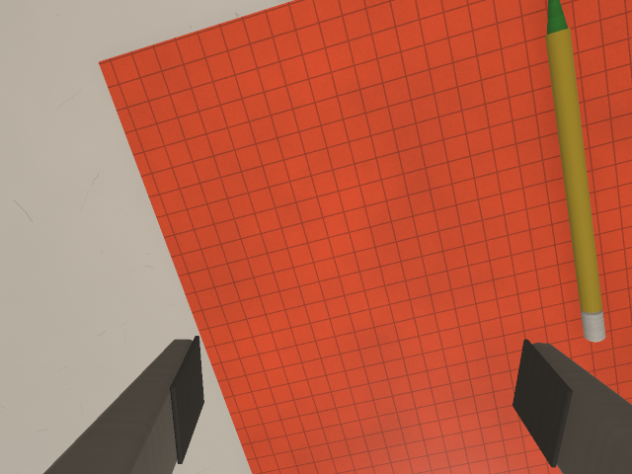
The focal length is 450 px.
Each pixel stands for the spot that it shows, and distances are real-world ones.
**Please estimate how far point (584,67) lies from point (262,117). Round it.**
11 cm.

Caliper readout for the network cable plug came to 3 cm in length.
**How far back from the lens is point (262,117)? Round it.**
16 cm.

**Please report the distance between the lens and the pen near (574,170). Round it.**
15 cm.

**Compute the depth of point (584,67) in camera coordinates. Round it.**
15 cm.

